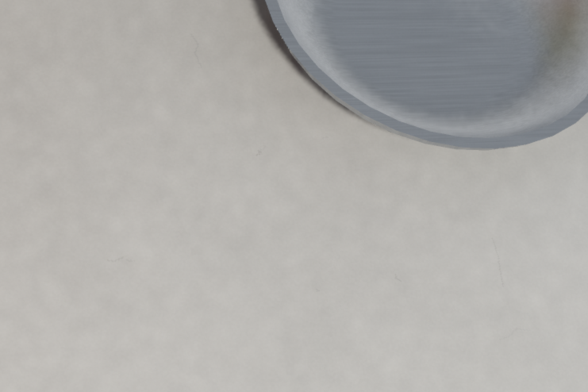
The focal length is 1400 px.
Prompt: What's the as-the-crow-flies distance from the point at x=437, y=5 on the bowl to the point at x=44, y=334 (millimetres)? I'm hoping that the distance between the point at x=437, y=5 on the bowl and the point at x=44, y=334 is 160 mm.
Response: 141

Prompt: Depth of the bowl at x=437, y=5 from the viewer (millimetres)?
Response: 370

